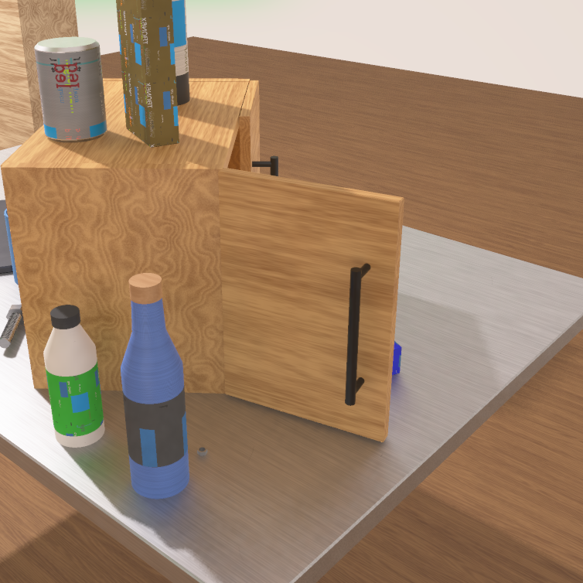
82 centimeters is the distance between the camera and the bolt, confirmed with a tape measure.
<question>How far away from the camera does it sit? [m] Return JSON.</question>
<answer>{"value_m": 0.82}</answer>
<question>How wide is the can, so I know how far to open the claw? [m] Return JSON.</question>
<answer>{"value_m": 0.053}</answer>
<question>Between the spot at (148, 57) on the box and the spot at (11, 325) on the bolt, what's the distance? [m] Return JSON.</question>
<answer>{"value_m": 0.317}</answer>
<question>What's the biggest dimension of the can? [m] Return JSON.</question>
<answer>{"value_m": 0.087}</answer>
